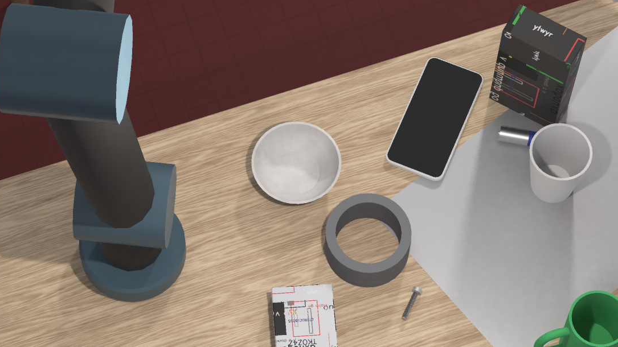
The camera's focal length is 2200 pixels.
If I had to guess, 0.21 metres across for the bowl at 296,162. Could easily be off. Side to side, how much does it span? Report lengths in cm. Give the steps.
Depth ≈ 259.9 cm
Edge pixels: (251, 162), (340, 162)
Span in pixels = 340 − 251 = 89 px
Real span = depth × span in pixels ÷ focal length = 259.9 × 89 ÷ 2200 = 10.5 cm
